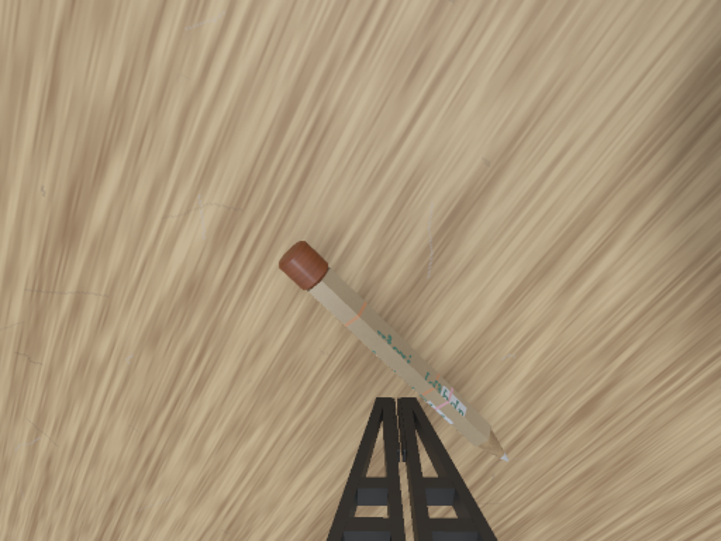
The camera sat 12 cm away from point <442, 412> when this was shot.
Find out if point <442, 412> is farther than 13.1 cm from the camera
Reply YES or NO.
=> NO
